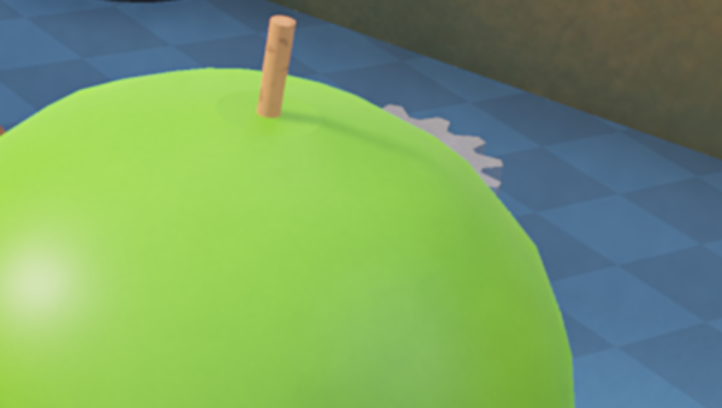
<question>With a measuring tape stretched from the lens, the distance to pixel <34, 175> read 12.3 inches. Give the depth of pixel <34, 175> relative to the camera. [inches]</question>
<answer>Using the given value, 12.3 inches.</answer>
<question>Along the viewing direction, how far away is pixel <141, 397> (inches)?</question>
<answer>11.5 inches from the camera.</answer>
